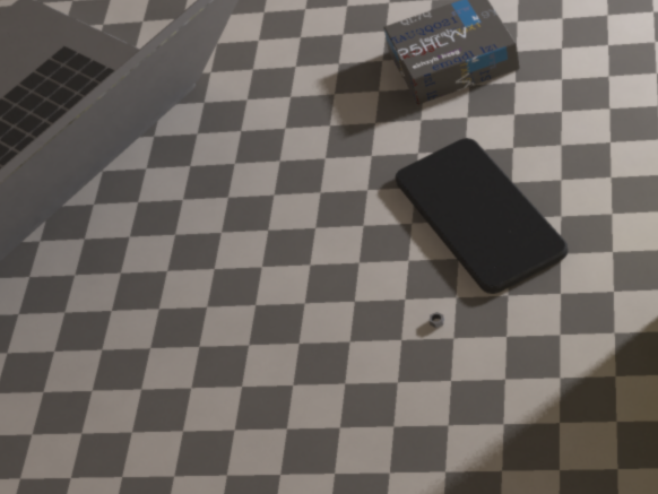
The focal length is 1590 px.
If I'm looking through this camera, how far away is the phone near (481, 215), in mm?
1168 mm
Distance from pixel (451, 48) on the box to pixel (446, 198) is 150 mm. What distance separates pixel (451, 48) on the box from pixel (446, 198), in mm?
150 mm
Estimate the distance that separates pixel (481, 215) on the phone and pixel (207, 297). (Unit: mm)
215 mm
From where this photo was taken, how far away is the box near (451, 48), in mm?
1291 mm
